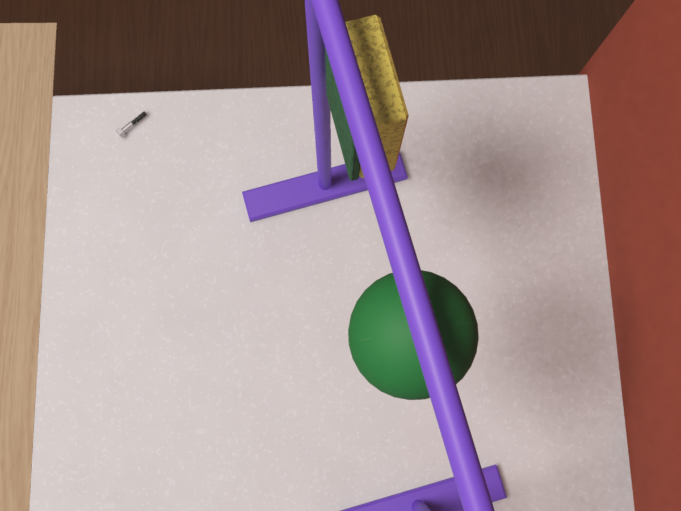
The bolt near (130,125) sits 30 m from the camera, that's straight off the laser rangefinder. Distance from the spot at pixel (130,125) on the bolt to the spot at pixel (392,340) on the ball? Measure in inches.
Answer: 19.4 inches.
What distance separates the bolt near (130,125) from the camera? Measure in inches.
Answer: 30 m can't be right. It looks like about 30.1 inches.
